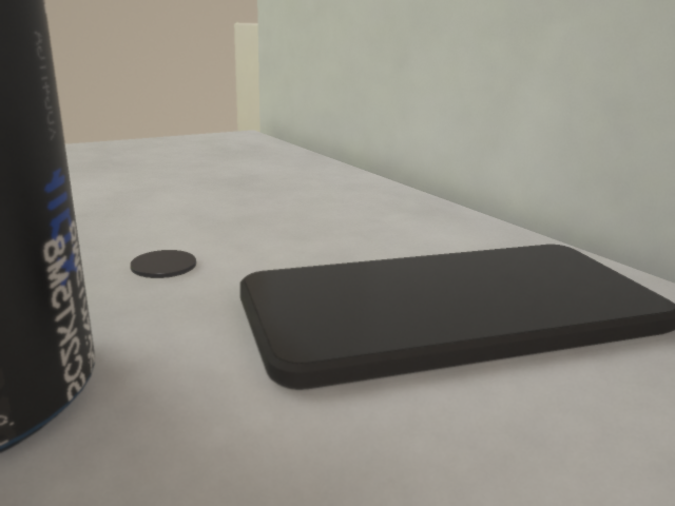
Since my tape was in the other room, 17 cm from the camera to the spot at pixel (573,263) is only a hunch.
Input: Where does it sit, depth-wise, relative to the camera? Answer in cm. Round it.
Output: ~23 cm
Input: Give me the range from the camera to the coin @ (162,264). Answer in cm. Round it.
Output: ~23 cm
